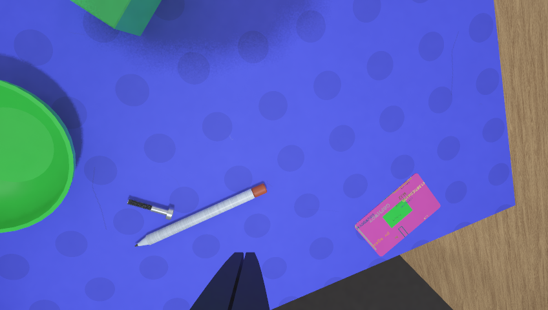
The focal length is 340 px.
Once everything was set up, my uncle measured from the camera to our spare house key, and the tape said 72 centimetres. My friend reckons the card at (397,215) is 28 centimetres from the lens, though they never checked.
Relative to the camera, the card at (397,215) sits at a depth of 36.6 centimetres.
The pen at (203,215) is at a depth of 31.5 centimetres.
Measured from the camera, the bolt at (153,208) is 30.5 centimetres away.
